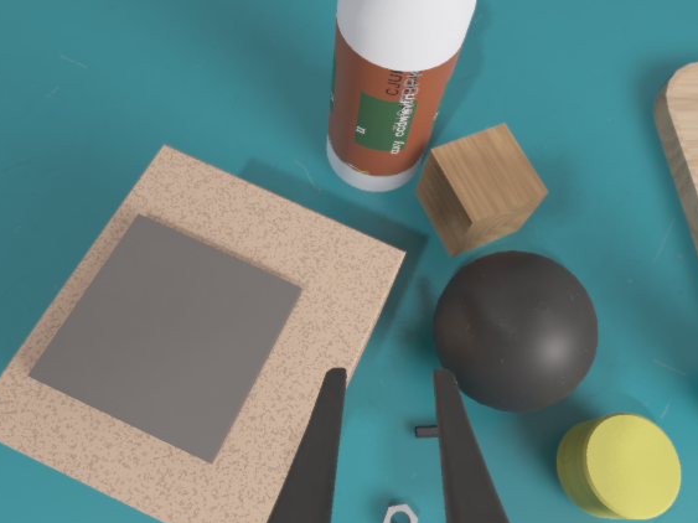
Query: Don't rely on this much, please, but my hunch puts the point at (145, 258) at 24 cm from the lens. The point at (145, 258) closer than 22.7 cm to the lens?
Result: yes
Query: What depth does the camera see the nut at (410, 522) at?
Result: Around 23.9 cm.
